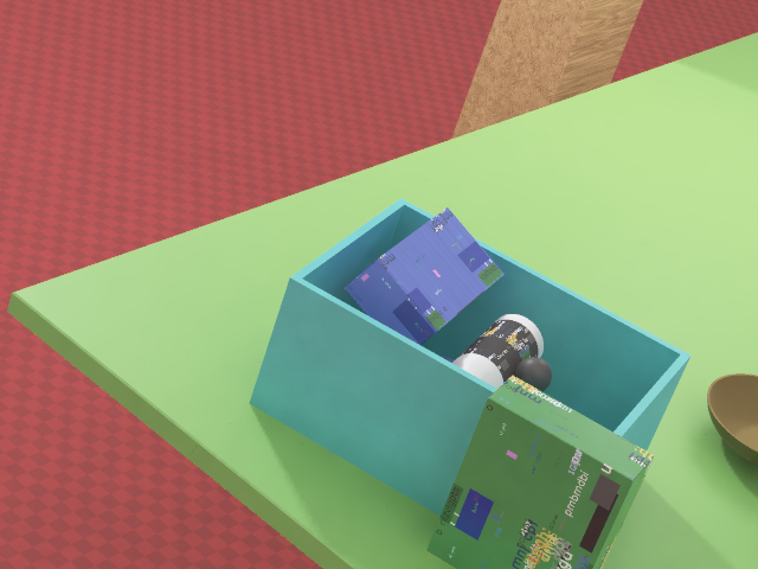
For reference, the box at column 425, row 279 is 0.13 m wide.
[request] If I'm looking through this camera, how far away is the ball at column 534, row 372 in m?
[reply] 2.76 m
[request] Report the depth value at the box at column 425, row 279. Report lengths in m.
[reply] 2.77 m
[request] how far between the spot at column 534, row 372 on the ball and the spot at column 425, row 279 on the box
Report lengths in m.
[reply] 0.2 m
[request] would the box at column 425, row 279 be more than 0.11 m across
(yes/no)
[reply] yes
